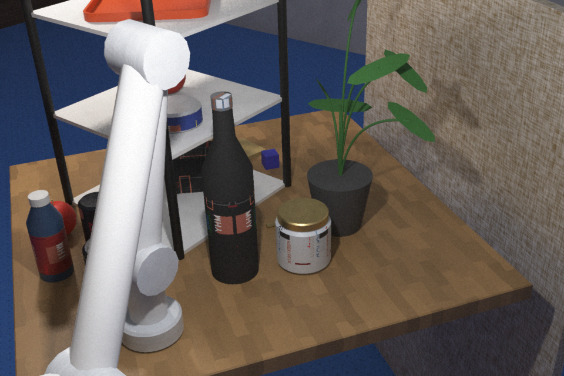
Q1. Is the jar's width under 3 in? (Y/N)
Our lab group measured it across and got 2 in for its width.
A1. Y.

